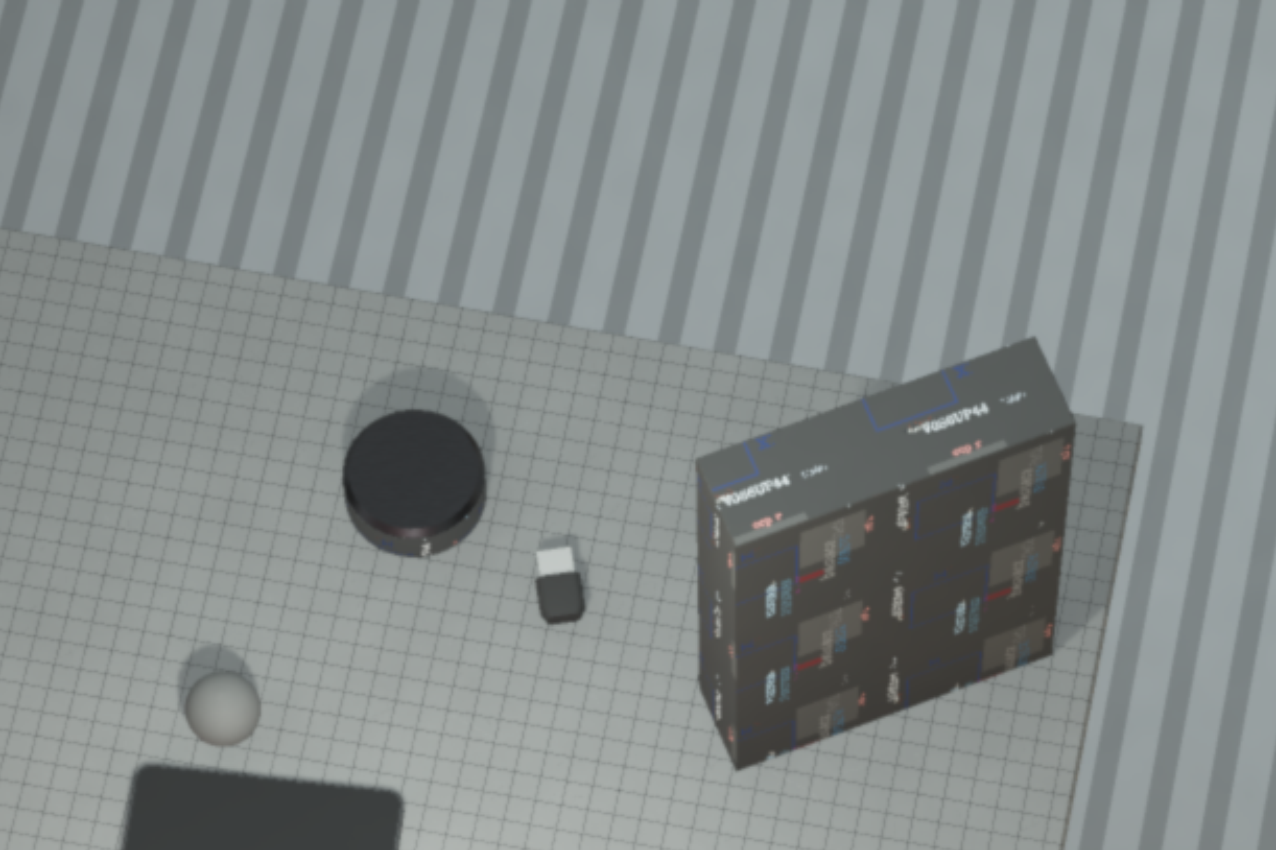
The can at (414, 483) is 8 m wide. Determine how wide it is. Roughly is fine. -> About 8 cm, going by the photo. Is 8 m a typo?
